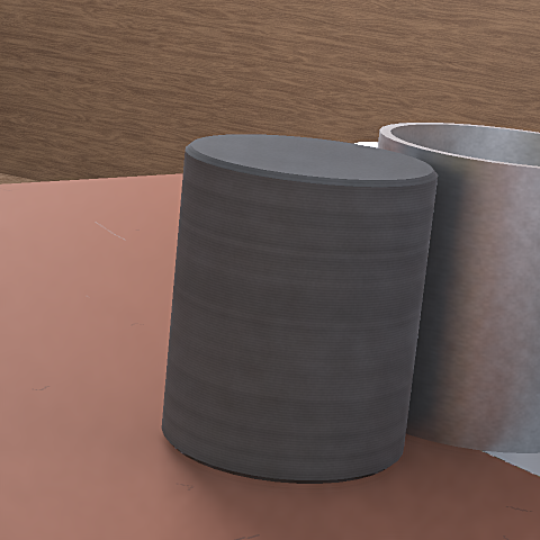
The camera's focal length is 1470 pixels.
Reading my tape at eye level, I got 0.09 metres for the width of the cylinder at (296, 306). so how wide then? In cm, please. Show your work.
Actual size ≈ 9.0 cm (your figure)
Answer: 9.0 cm
